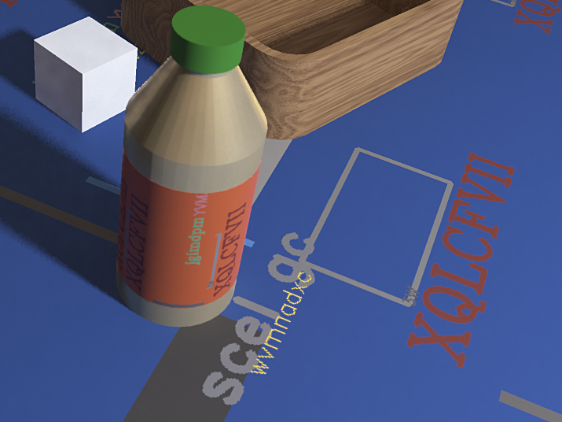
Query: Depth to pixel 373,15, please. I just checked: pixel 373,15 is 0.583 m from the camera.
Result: 0.583 m
